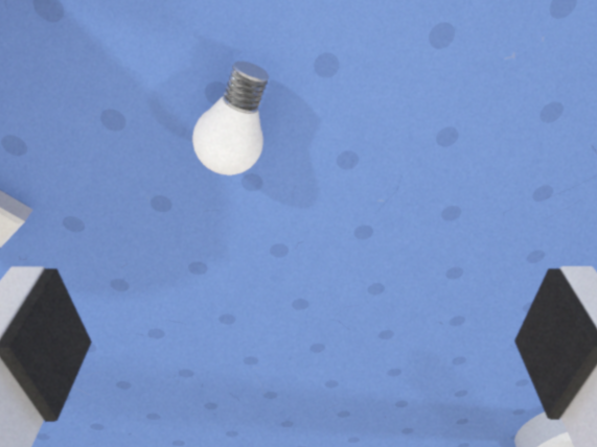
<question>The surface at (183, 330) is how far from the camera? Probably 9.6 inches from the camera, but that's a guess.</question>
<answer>approximately 9.4 inches</answer>
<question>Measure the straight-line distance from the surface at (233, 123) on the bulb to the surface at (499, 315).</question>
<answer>approximately 7.1 inches</answer>
